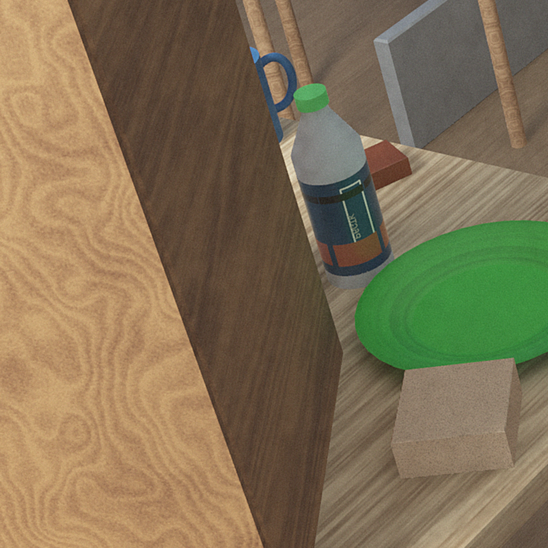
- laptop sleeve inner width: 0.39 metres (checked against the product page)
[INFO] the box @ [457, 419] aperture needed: 0.1 metres
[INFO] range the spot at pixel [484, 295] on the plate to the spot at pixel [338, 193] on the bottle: 0.16 metres
